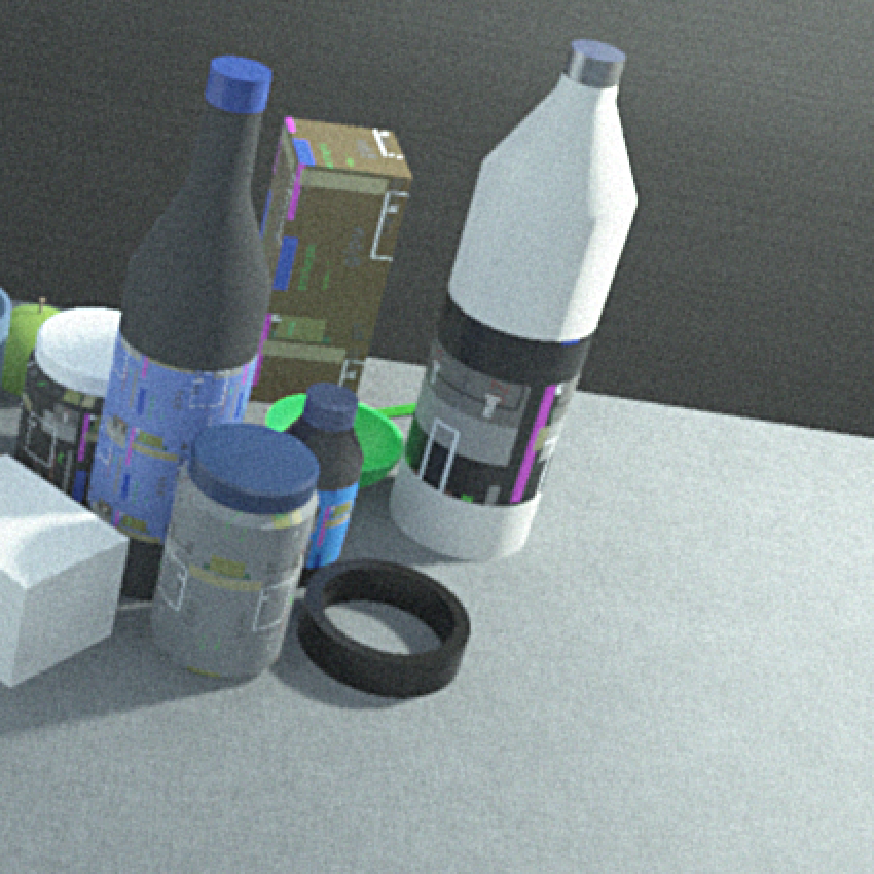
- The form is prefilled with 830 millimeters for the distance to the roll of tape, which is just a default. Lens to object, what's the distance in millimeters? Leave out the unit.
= 988
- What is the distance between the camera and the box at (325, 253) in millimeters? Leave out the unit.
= 1185
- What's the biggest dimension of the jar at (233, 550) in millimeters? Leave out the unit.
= 135
